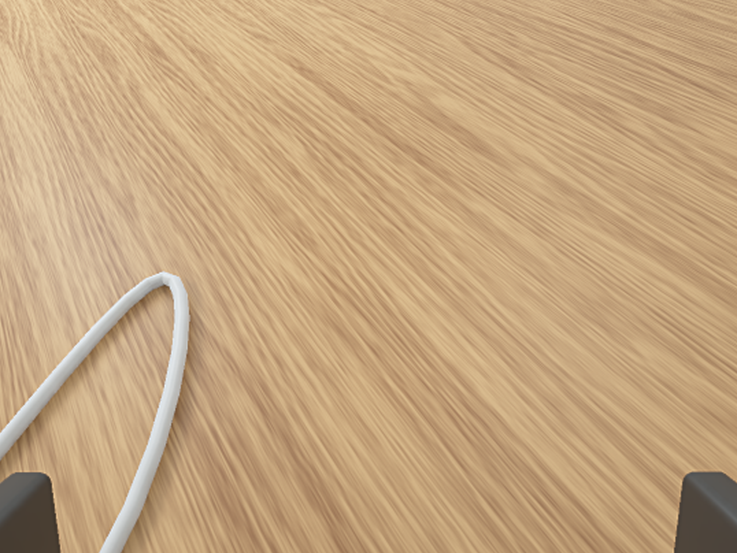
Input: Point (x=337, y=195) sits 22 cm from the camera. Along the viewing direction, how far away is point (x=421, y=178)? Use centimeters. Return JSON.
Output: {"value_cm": 23}
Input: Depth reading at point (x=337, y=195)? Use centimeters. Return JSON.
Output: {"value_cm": 22}
